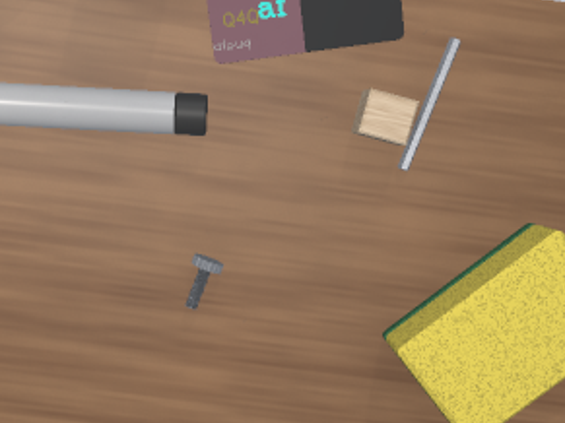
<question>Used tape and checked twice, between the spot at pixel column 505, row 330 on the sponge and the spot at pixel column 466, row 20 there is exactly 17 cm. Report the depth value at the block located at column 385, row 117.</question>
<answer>41 cm</answer>
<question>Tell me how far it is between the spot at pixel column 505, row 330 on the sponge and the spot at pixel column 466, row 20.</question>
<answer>17 cm</answer>
